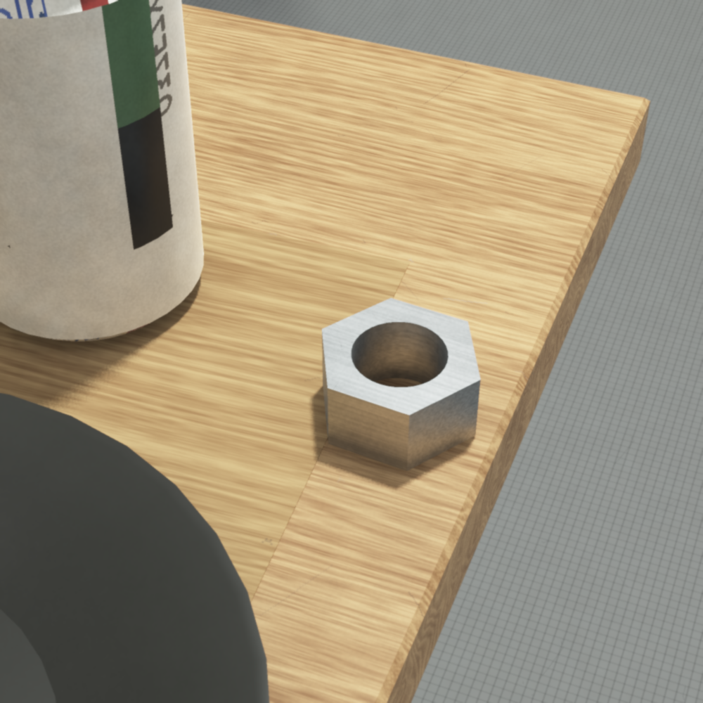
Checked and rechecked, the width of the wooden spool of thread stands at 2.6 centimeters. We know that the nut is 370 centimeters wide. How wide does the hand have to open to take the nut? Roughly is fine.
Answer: Roughly 4 centimeters. The 370 centimeters figure must have the wrong number or unit.
